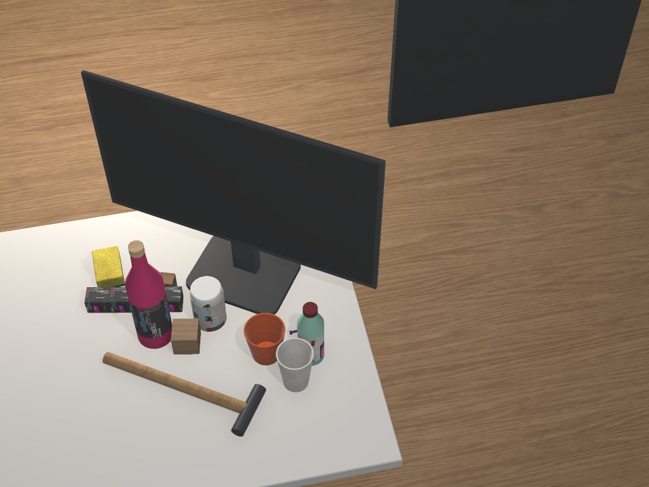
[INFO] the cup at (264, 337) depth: 2.2m.
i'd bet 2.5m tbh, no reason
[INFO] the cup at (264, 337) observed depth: 2.2m.
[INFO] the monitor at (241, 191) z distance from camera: 2.1m.
